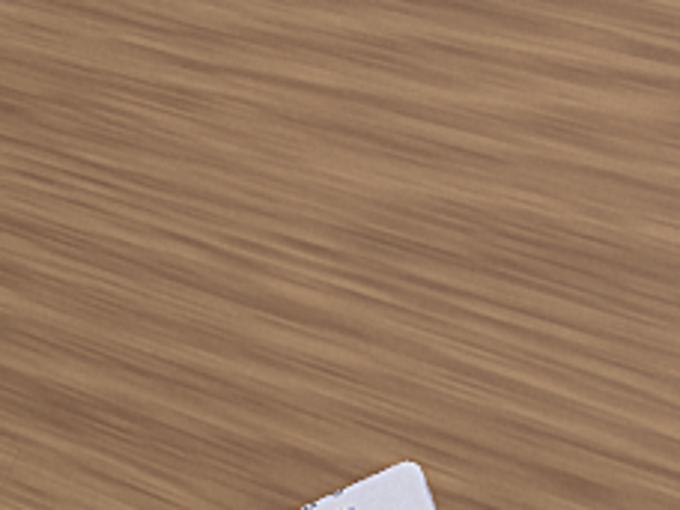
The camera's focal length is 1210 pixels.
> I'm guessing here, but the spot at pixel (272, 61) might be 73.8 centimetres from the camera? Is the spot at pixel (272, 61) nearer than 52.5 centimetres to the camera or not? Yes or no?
yes
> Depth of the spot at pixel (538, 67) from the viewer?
approx. 26 centimetres
